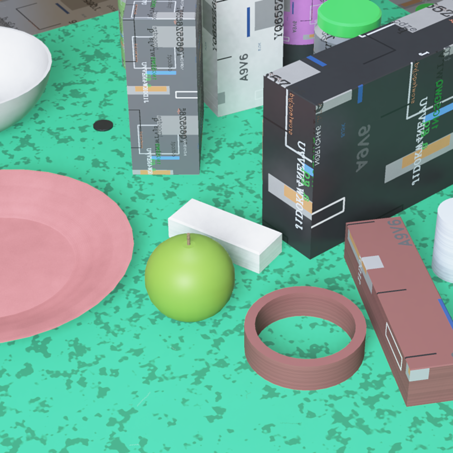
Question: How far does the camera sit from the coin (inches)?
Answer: That's 47.3 in.

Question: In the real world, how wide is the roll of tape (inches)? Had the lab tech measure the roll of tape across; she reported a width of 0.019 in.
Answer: About 3.5 in, going by the photo. Is 0.019 in a typo?

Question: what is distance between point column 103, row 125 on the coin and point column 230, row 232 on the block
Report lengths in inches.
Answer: Roughly 9.4 in in a straight line.

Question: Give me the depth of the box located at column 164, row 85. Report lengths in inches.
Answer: The camera is 42.4 in from the box located at column 164, row 85.

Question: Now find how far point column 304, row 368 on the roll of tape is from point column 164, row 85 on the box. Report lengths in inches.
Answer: roughly 12.3 in

